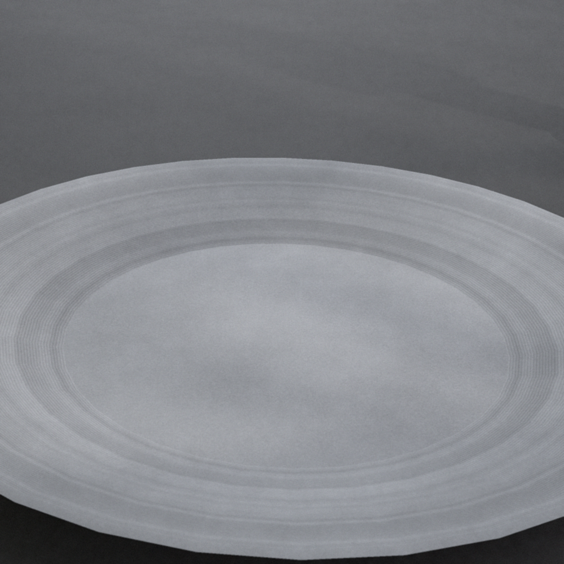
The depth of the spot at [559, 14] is 85.1 cm.
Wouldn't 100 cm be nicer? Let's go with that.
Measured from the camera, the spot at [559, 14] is 85.1 cm away.
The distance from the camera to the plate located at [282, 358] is 30.3 cm.
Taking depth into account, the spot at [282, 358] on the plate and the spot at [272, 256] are 7.6 cm apart.
